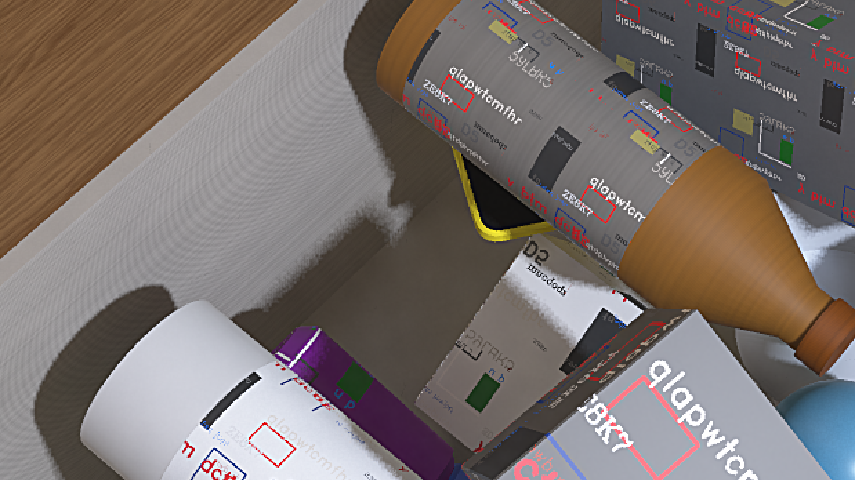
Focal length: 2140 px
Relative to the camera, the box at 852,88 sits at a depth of 83.9 centimetres.
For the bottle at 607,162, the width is 6.7 centimetres.
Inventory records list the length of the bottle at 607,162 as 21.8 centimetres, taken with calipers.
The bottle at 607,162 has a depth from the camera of 82.2 centimetres.
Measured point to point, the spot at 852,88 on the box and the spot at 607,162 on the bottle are 9.8 centimetres apart.
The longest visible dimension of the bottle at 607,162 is 21.8 centimetres.
